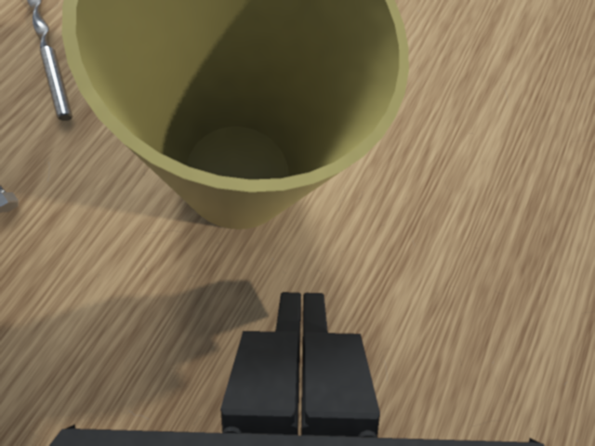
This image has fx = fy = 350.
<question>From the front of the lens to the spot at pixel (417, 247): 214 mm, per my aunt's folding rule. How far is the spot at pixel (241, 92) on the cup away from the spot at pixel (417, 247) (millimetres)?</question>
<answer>I get 135 mm.</answer>
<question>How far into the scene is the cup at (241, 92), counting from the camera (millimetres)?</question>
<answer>Depth: 177 mm.</answer>
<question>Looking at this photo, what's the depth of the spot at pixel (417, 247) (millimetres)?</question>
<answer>The camera is 214 mm from the spot at pixel (417, 247).</answer>
